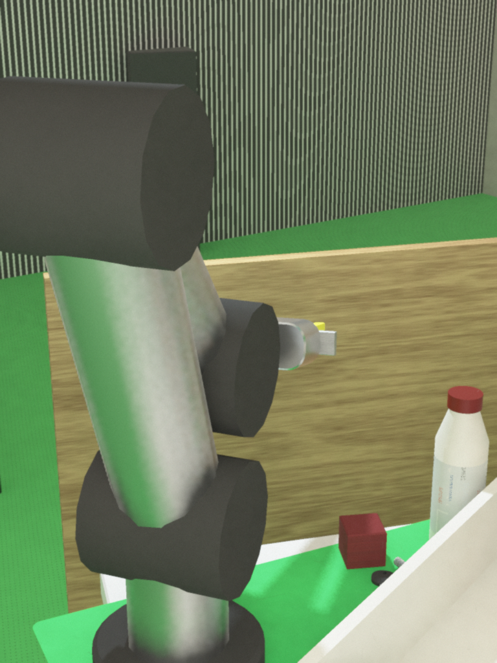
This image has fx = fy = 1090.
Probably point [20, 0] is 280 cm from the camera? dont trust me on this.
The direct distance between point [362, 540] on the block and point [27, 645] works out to 110 cm.
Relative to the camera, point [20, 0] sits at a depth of 349 cm.
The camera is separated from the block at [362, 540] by 93 cm.
